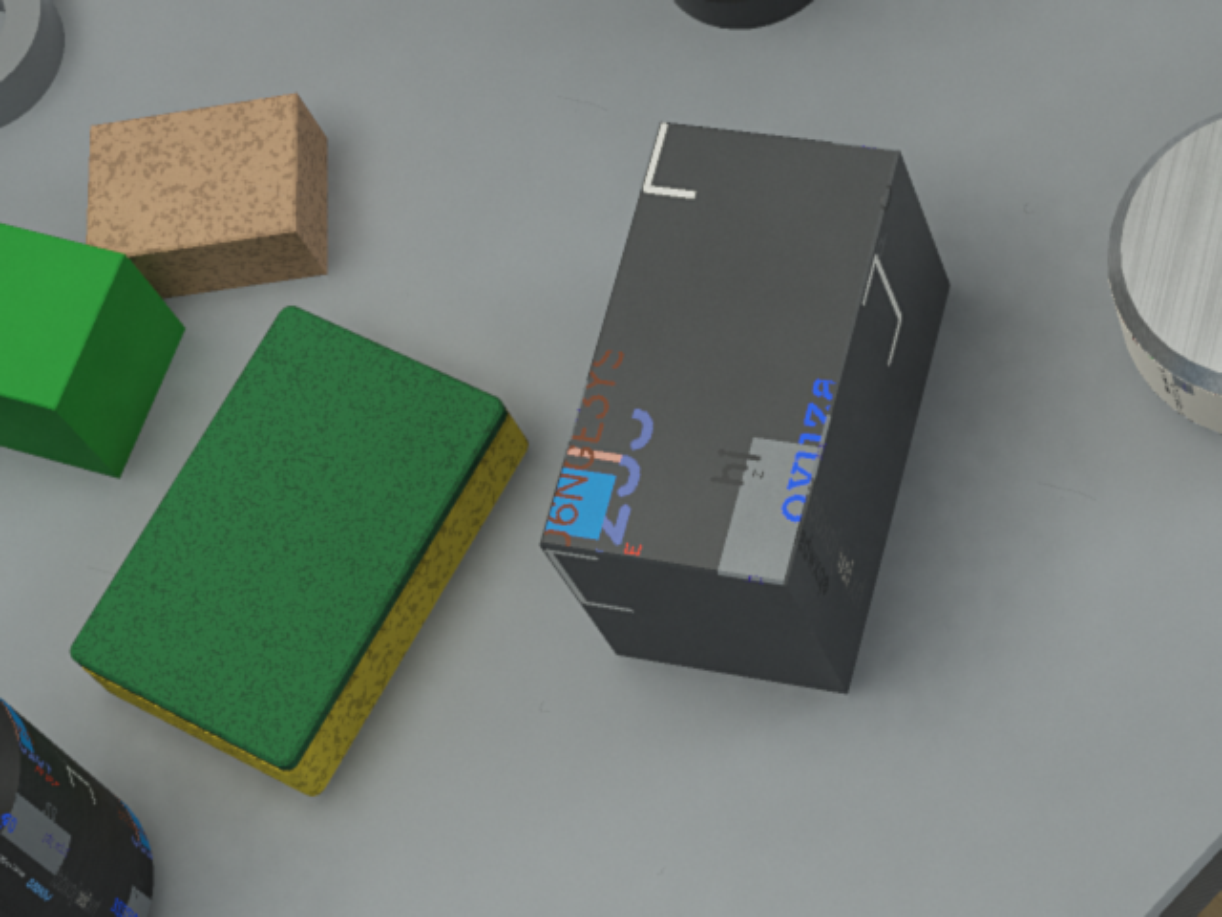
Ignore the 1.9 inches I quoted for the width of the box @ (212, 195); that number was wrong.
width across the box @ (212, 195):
2.6 inches.
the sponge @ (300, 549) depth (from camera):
37.6 inches.
